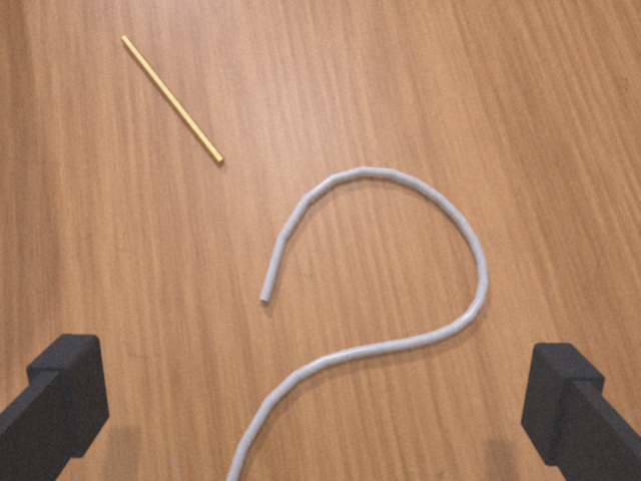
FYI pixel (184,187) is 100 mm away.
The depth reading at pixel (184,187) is 100 mm.
